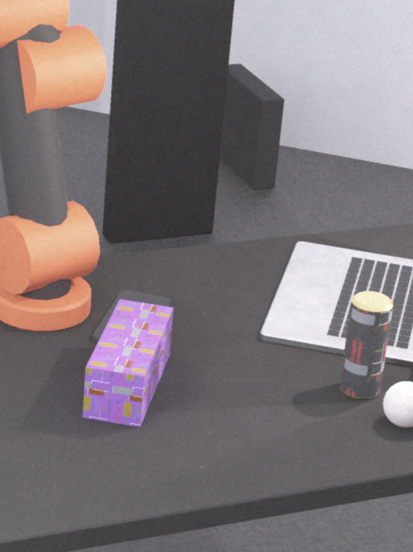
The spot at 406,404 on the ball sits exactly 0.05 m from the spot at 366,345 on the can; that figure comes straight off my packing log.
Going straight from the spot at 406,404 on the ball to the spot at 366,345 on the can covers 0.05 m.
